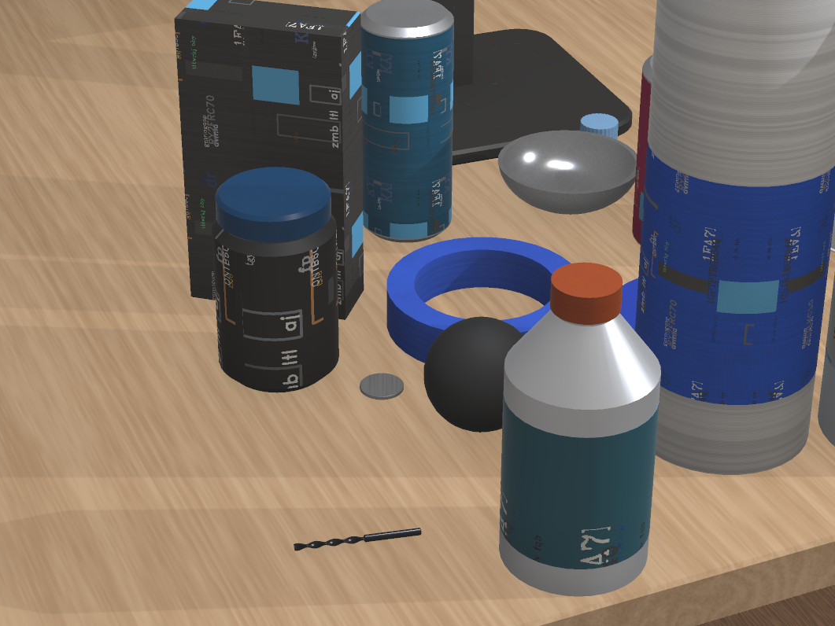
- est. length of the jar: 11.4 cm.
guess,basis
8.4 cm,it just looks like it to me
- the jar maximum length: 11.4 cm.
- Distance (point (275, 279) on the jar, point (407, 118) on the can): 17.4 cm.
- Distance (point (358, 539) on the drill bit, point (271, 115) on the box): 24.3 cm.
